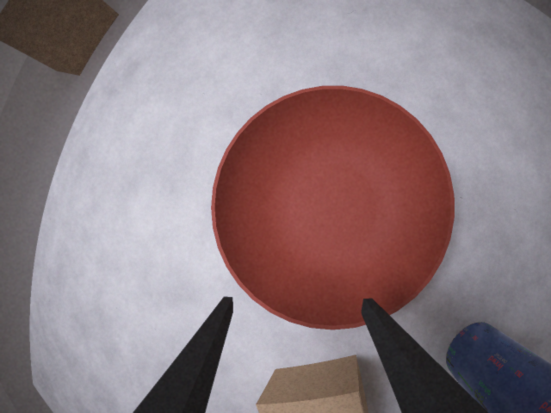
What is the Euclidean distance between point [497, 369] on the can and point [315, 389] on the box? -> About 123 mm.
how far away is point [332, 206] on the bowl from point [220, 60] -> I get 192 mm.
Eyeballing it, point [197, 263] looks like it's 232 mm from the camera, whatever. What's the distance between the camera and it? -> Somewhere near 226 mm.
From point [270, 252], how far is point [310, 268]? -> I'd say 33 mm.
